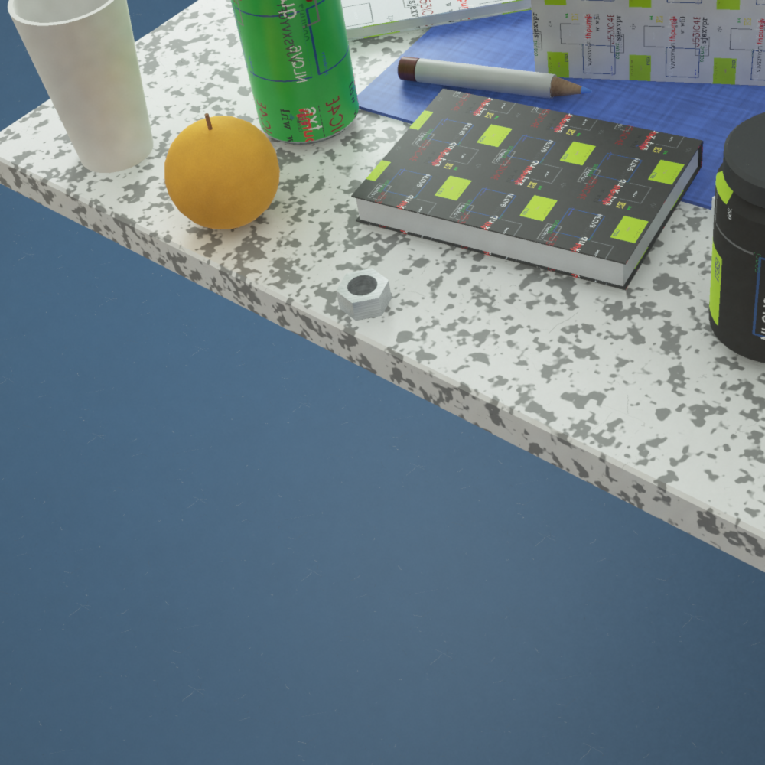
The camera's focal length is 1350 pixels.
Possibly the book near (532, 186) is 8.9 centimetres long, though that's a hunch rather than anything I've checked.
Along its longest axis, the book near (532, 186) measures 17.2 centimetres.
